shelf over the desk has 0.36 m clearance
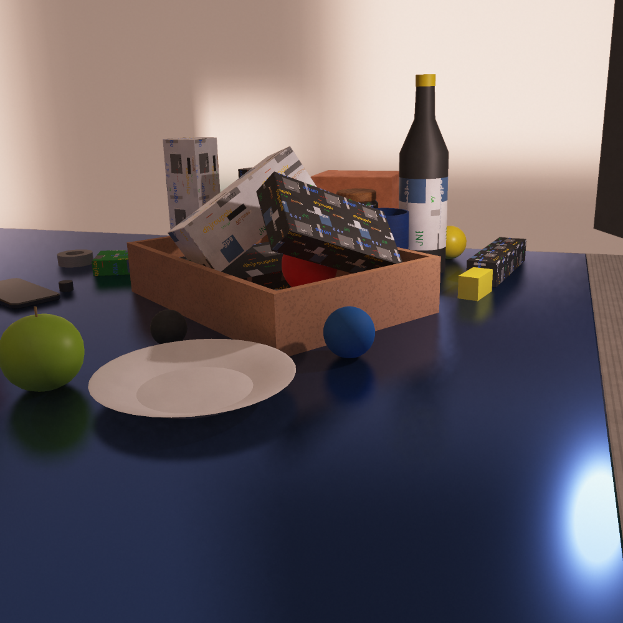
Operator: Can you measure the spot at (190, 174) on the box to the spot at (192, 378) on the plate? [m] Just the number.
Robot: 0.708
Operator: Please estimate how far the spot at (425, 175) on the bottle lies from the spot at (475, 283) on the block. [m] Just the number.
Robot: 0.202
